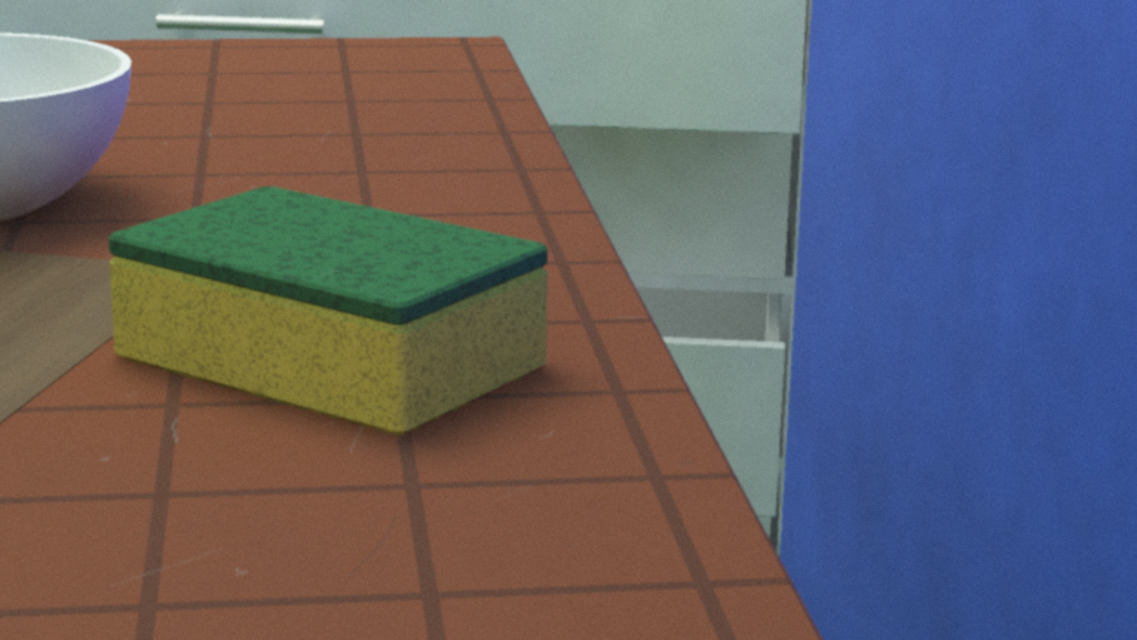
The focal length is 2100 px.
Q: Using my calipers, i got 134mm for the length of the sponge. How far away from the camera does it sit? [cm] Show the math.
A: Physical size = 13.4 cm (your figure)
Opposite edges: (111, 263), (545, 355)
Apparent size = sqrt((545 - 111)^2 + (355 - 263)^2) = 444 px
Depth = focal length * physical size / apparent size = 2100 * 13.4 / 444 = 63.4 cm
